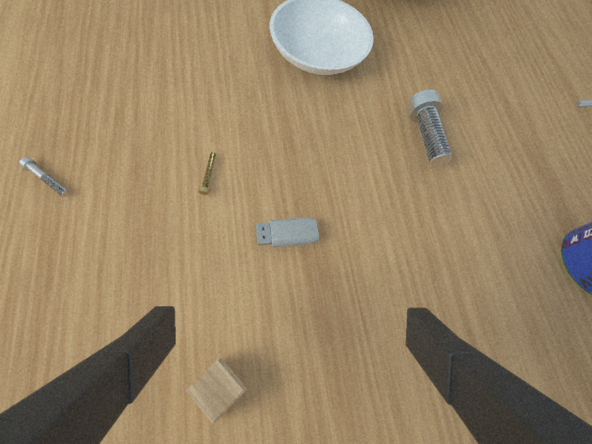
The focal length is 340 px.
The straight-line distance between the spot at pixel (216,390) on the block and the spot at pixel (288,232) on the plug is 9.7 cm.
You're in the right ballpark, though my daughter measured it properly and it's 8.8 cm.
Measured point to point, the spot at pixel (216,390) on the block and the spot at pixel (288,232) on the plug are 8.8 cm apart.
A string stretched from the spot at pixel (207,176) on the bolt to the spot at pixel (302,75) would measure 11.2 cm.
